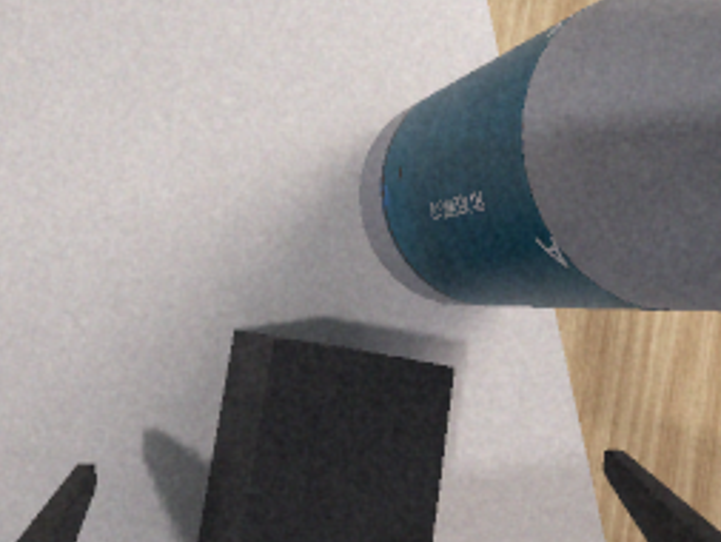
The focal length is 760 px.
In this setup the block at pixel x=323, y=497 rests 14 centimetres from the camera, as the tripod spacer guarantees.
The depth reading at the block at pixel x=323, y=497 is 14 centimetres.
